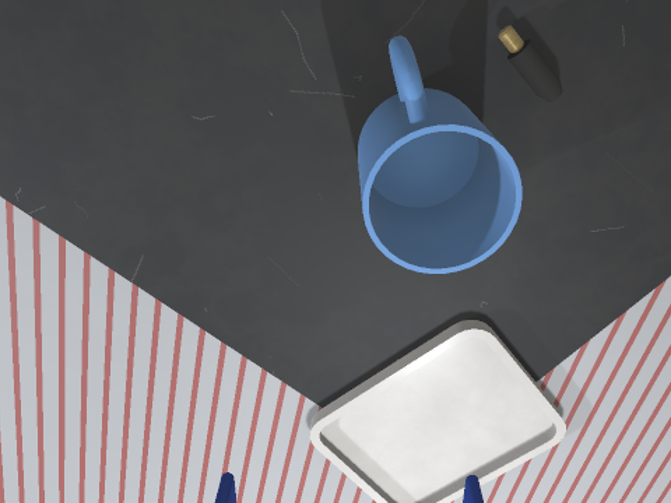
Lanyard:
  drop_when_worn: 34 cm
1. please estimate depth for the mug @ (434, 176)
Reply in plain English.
The depth of the mug @ (434, 176) is 35.8 cm.
